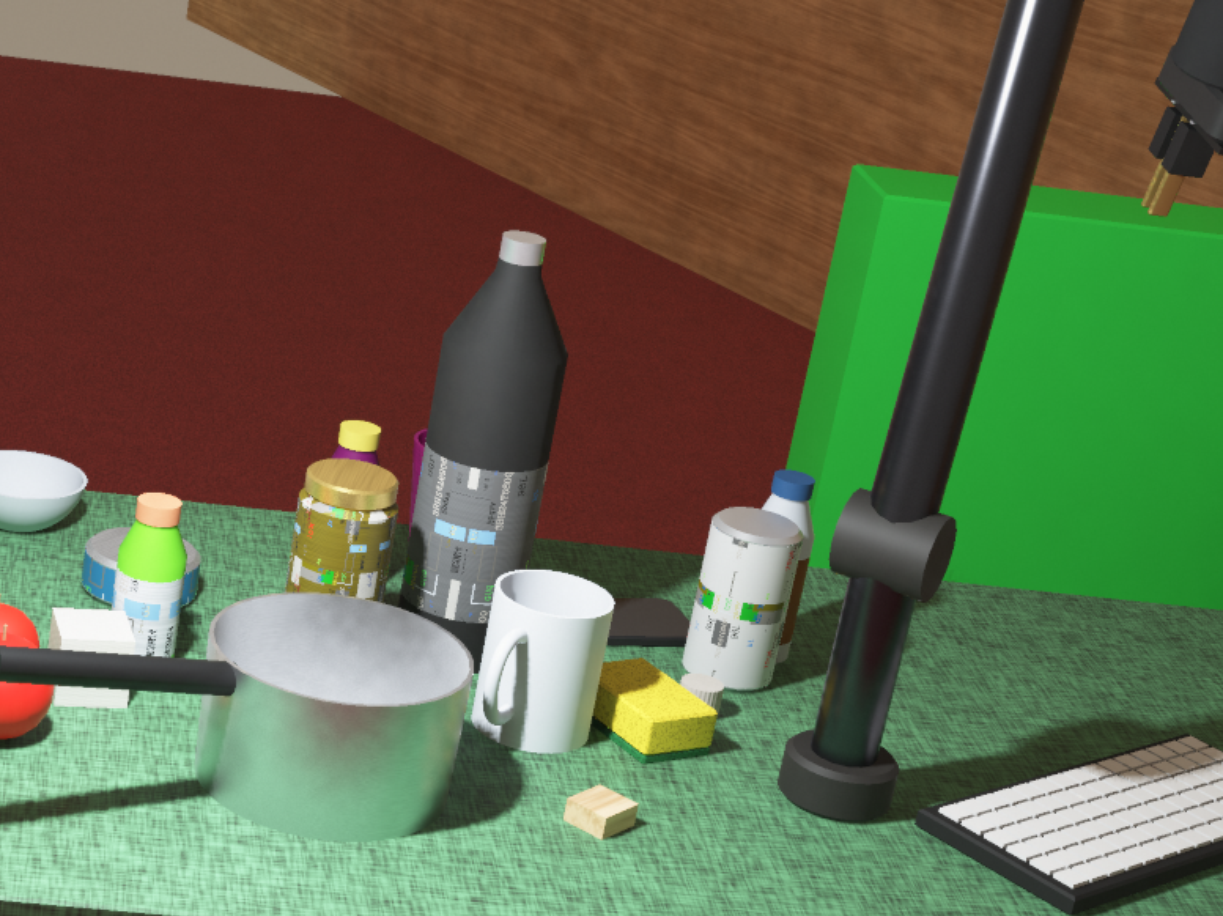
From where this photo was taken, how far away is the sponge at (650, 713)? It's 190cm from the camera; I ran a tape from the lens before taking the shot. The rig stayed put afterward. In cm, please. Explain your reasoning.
Depth = 190.0 cm (as stated)
So the depth is 190.0 cm.
